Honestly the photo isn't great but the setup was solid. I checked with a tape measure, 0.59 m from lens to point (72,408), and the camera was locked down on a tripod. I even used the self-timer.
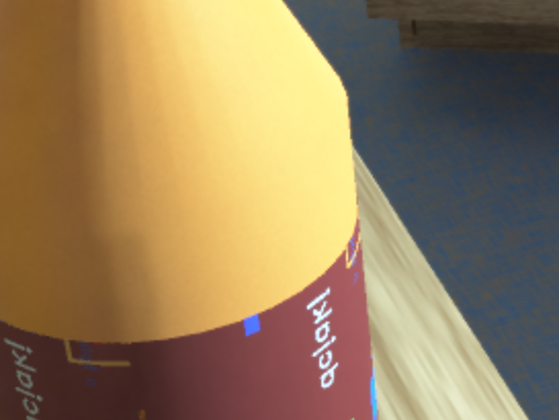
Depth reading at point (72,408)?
0.59 m
